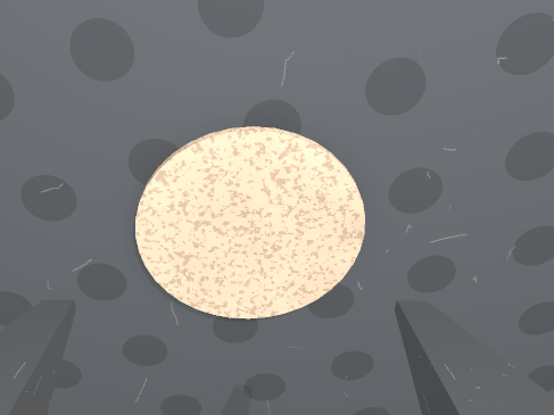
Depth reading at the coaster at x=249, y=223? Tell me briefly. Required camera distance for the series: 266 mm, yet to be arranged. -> The coaster at x=249, y=223 sits about 235 mm away.
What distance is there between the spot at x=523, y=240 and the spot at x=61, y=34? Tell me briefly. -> Approximately 223 mm.
